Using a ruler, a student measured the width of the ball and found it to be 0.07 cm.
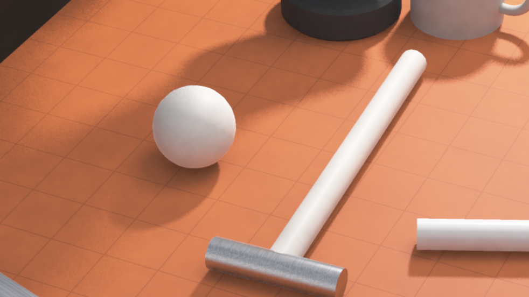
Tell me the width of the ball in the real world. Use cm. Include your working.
0.07 cm can't be right, so I'll go by the picture.
Distance from the camera ≈ 140.4 cm
Endpoints: (152, 126), (235, 126)
Span in the image = 235 - 152 = 83 px
Focal length ≈ 1680 px
Real span = distance from the camera · span in the image / focal length = 140.4 · 83 / 1680 = 6.9 cm
